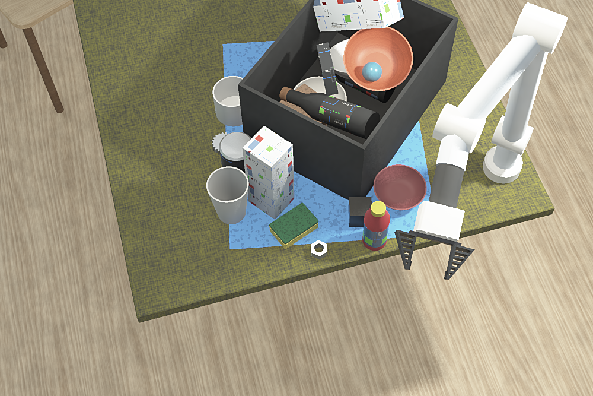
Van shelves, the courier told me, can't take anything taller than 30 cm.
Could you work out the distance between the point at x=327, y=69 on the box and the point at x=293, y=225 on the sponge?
33 cm

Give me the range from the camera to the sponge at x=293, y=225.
189 cm

